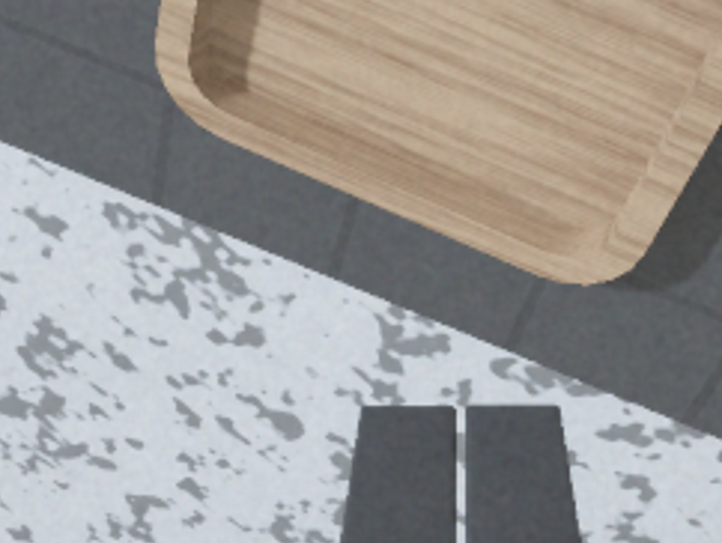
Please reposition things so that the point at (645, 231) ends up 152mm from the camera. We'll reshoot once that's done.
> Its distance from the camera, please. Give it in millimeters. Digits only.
196
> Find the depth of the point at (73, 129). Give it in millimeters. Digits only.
244
